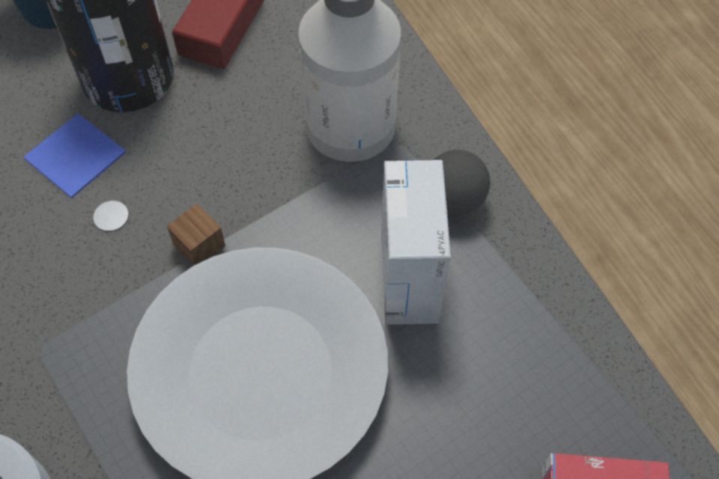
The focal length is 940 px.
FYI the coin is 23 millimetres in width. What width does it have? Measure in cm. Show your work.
True span ≈ 2.3 cm (your figure)
Answer: 2.3 cm
